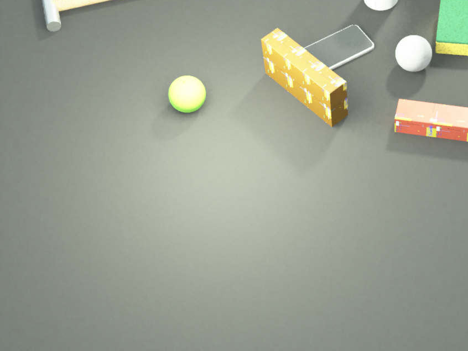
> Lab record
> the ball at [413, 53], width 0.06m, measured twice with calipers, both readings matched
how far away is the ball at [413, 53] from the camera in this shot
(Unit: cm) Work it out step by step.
Actual span = 6.0 cm (from the question)
Endpoints: (395, 53), (431, 53)
Span in the image = 431 - 395 = 36 px
Focal length ≈ 1170 px
Distance = focal length × actual span / span in the image = 1170 × 6.0 / 36 = 195.0 cm
